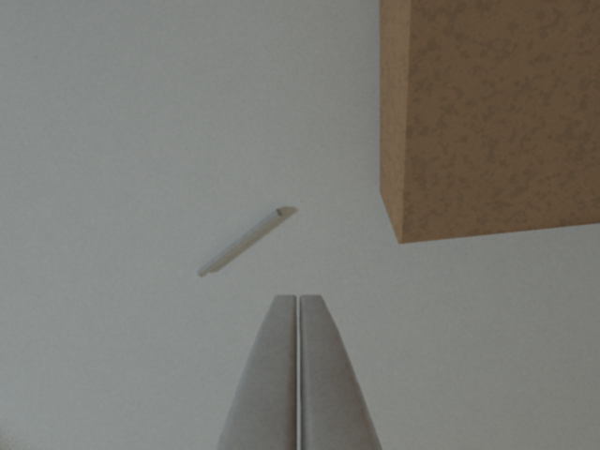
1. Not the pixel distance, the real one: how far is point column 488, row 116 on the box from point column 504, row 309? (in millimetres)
The straight-line distance between point column 488, row 116 on the box and point column 504, row 309 is 123 mm.
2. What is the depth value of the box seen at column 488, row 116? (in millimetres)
The box seen at column 488, row 116 has a depth from the camera of 104 mm.
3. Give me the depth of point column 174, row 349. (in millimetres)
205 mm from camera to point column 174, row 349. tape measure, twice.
Point column 174, row 349 sits 205 mm from the camera.
